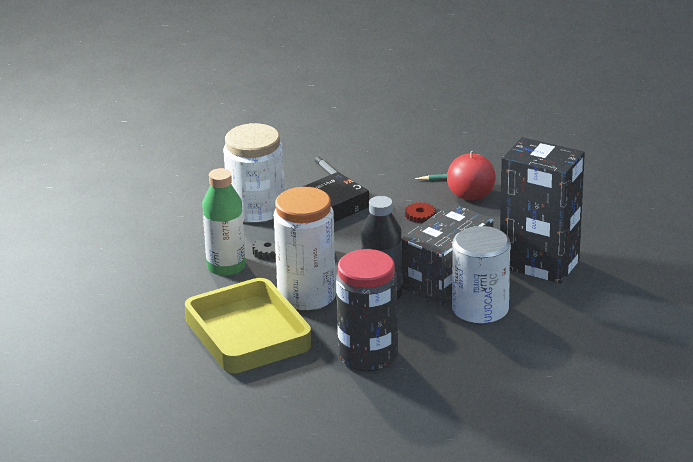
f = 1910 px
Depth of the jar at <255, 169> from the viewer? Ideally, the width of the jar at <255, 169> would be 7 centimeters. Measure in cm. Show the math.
Actual size ≈ 7.3 cm
Edges: (232, 174), (283, 171)
Size in pixels = √((283 − 232)² + (174 − 171)²) = 51 px
Depth = focal length × actual size / size in pixels = 1910 × 7.3 / 51 = 273.4 cm
